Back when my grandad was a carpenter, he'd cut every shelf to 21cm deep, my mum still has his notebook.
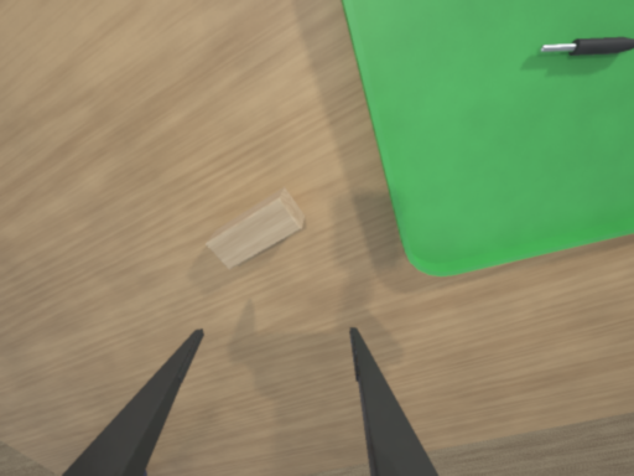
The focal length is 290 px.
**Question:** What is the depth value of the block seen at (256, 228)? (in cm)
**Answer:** about 20.8 cm

